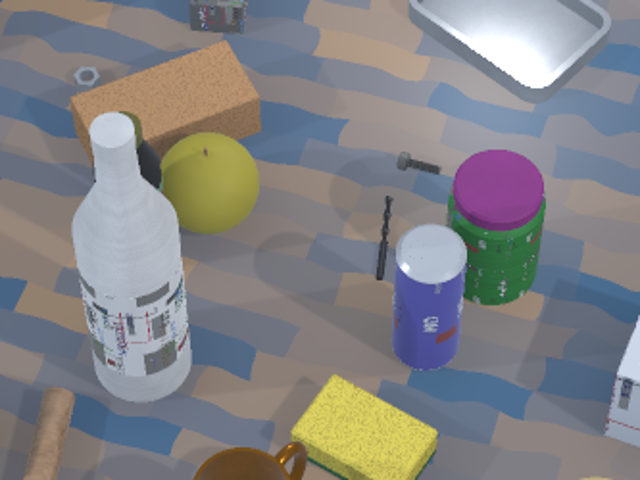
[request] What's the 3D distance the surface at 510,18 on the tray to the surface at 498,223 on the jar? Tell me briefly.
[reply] Roughly 1 ft.
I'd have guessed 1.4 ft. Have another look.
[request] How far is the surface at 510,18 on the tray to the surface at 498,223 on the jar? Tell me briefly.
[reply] Somewhere around 1 ft.
